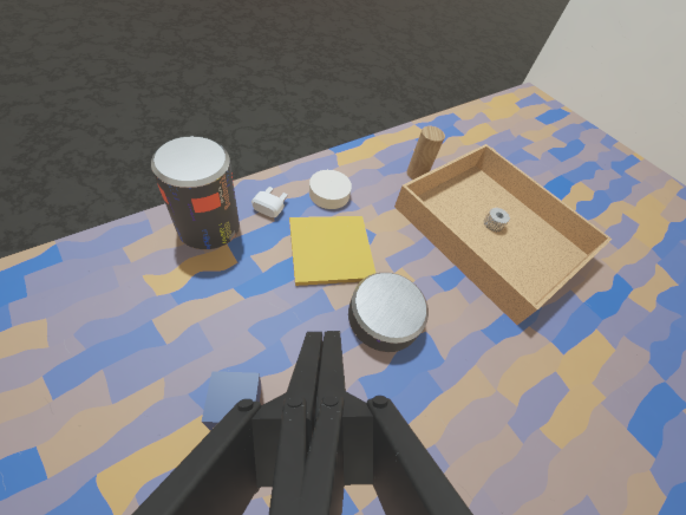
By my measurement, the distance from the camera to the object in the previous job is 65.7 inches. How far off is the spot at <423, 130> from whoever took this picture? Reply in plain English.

It's 19.5 inches away.

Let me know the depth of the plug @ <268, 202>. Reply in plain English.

The camera is 17.8 inches from the plug @ <268, 202>.

